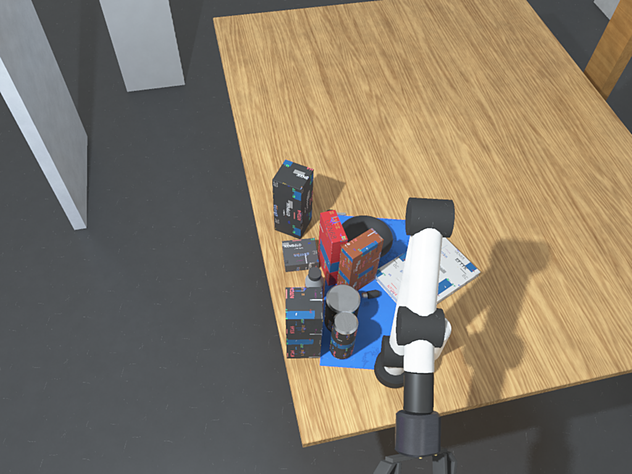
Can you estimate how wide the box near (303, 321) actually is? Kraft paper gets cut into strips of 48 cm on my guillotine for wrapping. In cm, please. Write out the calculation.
Distance ≈ 110.3 cm
Endpoints: (286, 322), (322, 322)
Size in pixels = 322 - 286 = 36 px
Focal length ≈ 560 px
Physical size = distance * size in pixels / focal length = 110.3 * 36 / 560 = 7.1 cm
